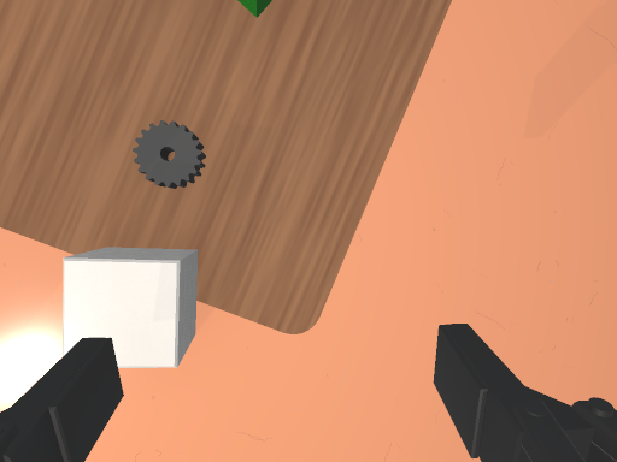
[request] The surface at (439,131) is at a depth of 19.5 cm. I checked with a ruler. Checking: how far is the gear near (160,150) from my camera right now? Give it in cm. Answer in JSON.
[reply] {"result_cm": 16.7}
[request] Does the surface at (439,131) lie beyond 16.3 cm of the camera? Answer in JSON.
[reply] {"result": true}
